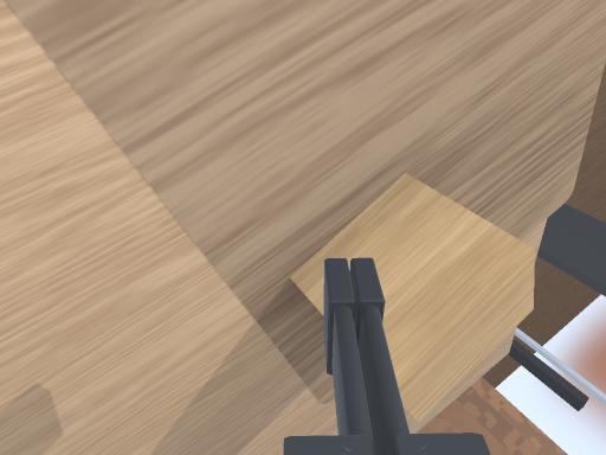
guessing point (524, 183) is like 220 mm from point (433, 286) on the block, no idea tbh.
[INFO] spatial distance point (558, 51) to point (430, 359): 203 mm
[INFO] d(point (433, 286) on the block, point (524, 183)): 181 mm
